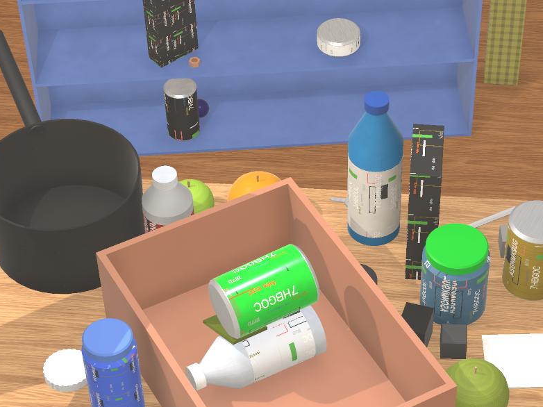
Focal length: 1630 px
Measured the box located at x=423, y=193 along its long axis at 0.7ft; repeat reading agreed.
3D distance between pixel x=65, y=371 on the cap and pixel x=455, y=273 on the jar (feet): 1.7
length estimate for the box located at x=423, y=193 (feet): 0.7
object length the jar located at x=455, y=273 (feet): 0.4
